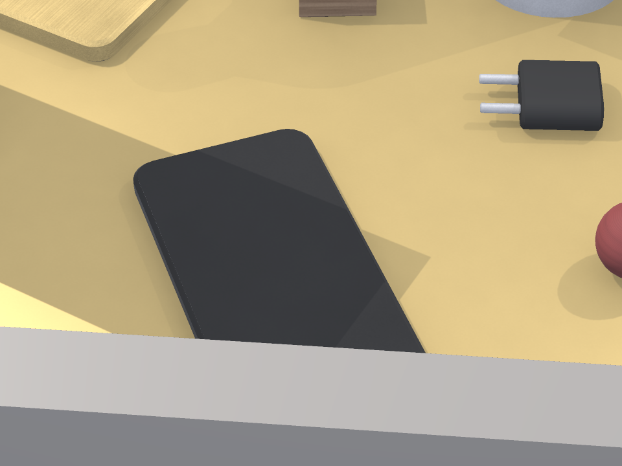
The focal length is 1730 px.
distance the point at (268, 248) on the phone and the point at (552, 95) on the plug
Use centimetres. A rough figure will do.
14 cm

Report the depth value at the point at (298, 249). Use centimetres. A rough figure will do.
67 cm

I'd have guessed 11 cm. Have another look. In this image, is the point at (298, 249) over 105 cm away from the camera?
No

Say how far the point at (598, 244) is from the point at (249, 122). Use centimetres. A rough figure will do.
16 cm

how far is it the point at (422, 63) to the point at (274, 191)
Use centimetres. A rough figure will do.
11 cm

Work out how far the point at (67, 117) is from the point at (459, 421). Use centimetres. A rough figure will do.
45 cm

